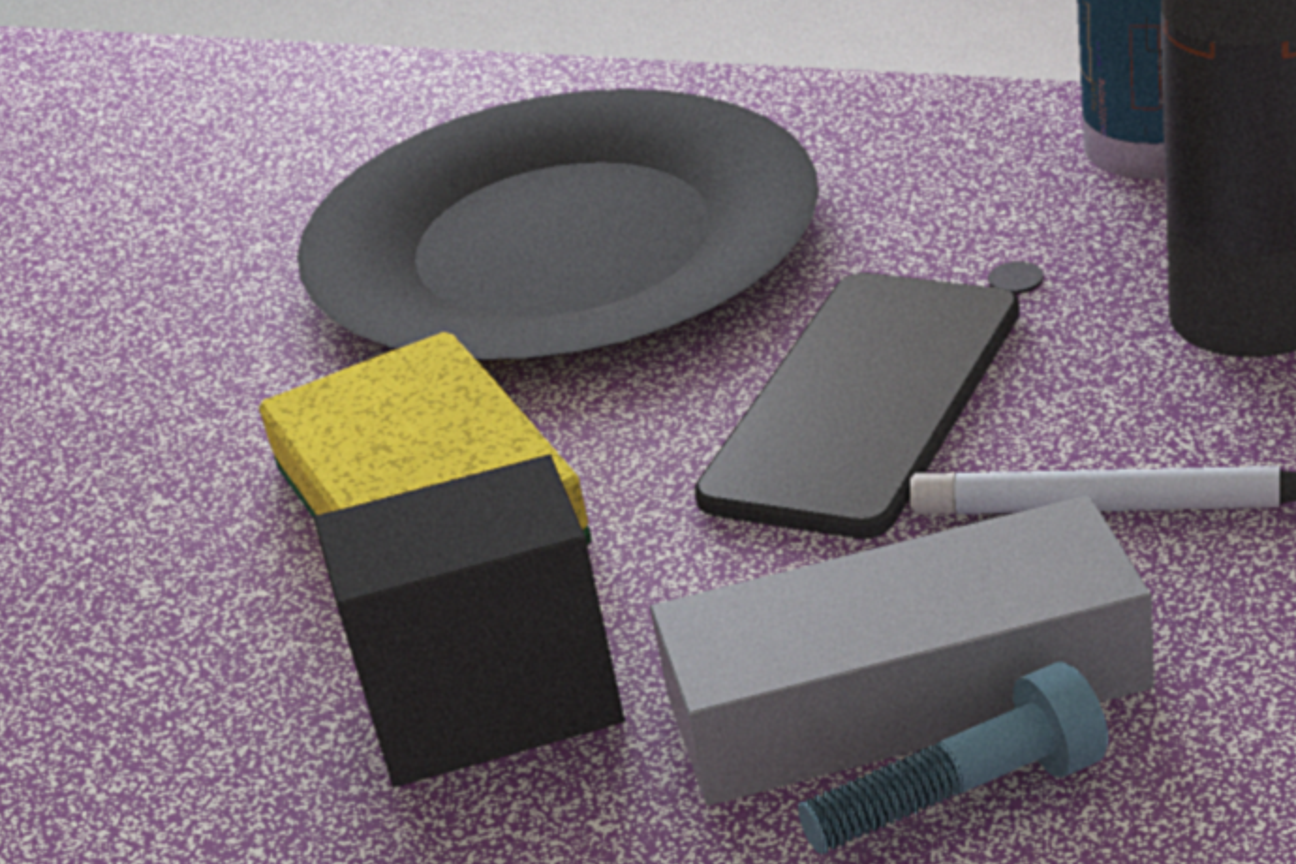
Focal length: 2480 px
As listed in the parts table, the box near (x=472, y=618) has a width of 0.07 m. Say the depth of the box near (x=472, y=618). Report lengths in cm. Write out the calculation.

Physical size ≈ 7.0 cm (given)
Edge pixels: (351, 652), (593, 583)
Size in the image = sqrt((593 - 351)^2 + (652 - 583)^2) = 252 px
Depth = focal length * physical size / size in the image = 2480 * 7.0 / 252 = 68.9 cm
